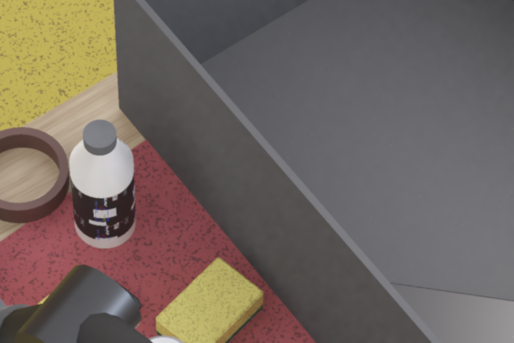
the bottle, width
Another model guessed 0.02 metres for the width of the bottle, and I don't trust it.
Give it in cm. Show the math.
Distance ≈ 204.9 cm
Endpoints: (71, 185), (134, 181)
Size in the image = sqrt((134 - 71)^2 + (185 - 181)^2) = 63 px
Focal length ≈ 2260 px
Real size = distance * size in the image / focal length = 204.9 * 63 / 2260 = 5.7 cm
